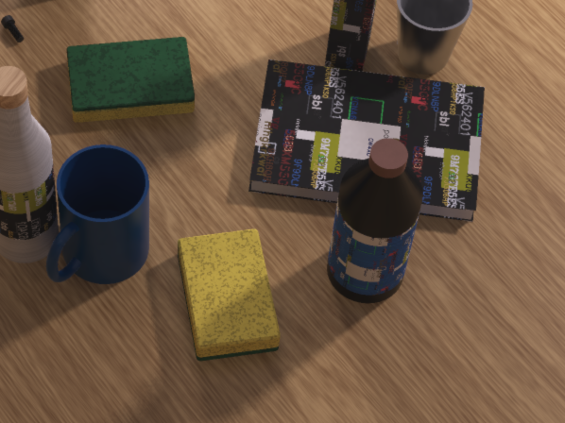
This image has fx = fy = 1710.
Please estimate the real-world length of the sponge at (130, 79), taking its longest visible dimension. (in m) 0.11
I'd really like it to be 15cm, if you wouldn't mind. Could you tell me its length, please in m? 0.11
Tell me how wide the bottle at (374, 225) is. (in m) 0.07
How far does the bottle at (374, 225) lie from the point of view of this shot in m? 1.4
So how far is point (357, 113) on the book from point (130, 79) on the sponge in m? 0.21
